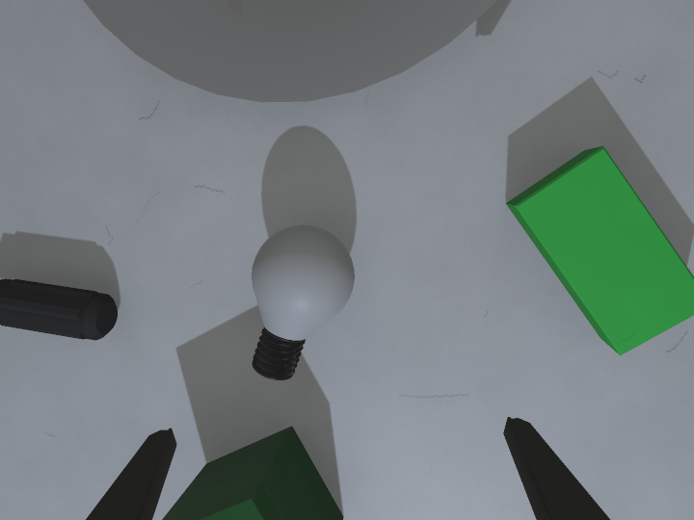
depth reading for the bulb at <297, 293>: 14.6 cm
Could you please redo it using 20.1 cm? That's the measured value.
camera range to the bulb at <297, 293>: 20.1 cm
